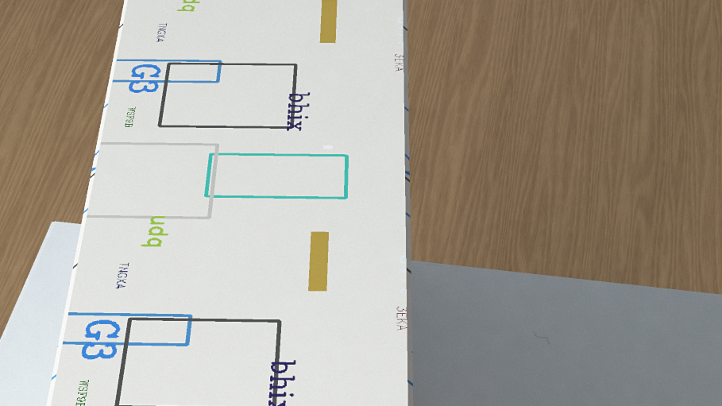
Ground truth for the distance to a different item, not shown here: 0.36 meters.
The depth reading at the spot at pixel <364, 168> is 0.319 meters.
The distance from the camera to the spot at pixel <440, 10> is 2.125 meters.
